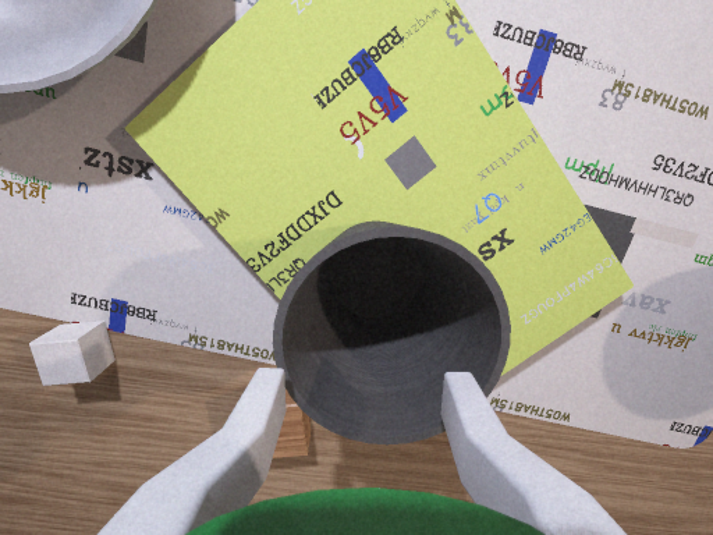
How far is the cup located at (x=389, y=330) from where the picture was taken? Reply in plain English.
Close to 196 millimetres.
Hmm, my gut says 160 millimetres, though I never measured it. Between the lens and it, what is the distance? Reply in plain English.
196 millimetres.
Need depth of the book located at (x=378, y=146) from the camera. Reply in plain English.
Maybe 189 millimetres.
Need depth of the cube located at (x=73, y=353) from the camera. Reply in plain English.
About 204 millimetres from the camera.
